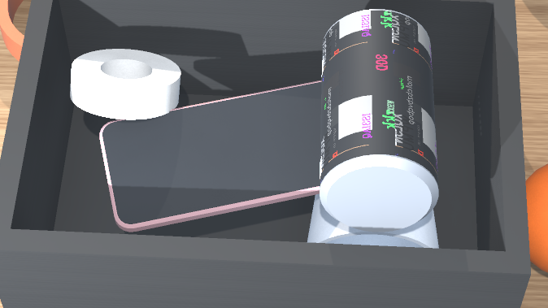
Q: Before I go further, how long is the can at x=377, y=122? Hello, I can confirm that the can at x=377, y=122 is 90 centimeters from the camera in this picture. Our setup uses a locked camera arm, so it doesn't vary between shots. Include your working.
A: Depth ≈ 90.0 cm (your figure)
Opposite edges: (379, 9), (379, 232)
Apparent size = 232 - 9 = 223 px
Focal length ≈ 1420 px
Physical size = depth * apparent size / focal length = 90.0 * 223 / 1420 = 14.1 cm
